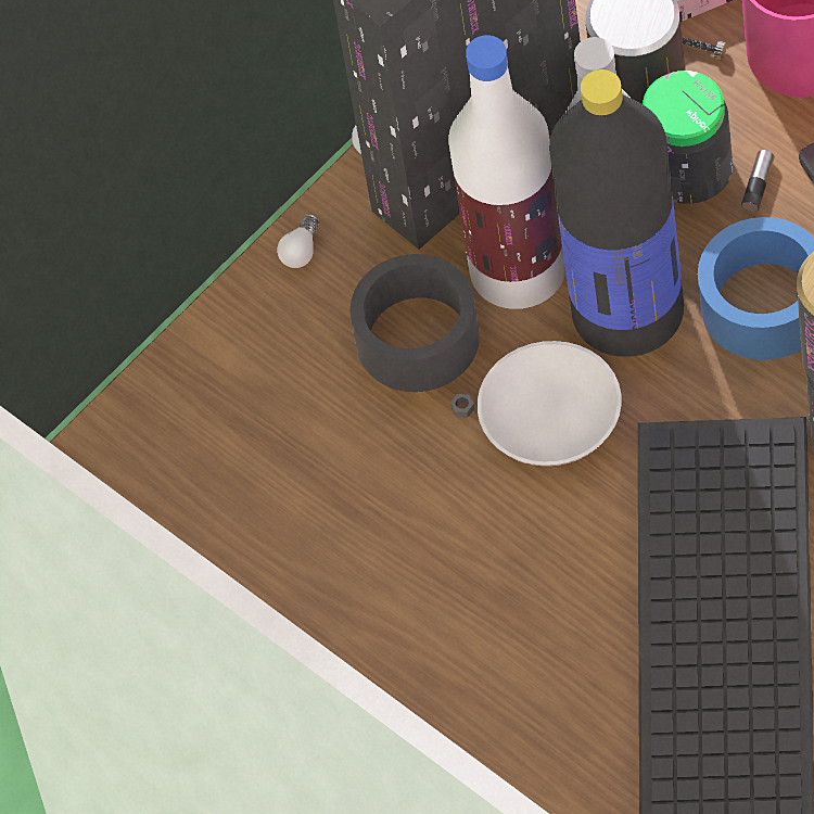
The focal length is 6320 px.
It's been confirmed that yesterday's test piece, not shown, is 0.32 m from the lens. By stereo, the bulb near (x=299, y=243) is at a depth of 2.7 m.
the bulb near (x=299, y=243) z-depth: 2.7 m
